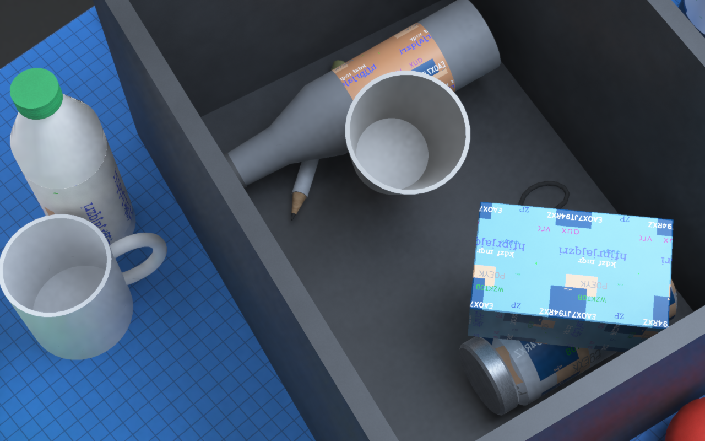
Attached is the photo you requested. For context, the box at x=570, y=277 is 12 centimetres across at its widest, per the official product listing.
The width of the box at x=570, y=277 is 12 centimetres.
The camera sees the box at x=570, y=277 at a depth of 71.6 centimetres.
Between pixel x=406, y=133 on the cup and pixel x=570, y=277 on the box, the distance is 19.6 centimetres.
